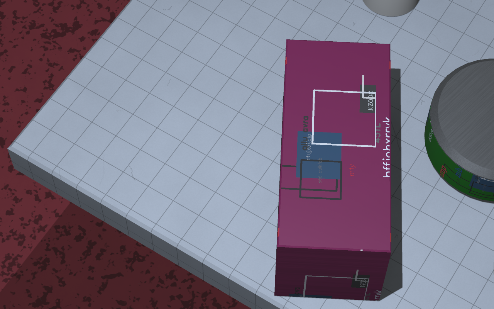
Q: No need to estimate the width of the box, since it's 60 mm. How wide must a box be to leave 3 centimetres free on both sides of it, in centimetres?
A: 12 centimetres
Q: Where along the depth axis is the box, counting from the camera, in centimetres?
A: 66.6 centimetres
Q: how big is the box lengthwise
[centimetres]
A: 14.7 centimetres
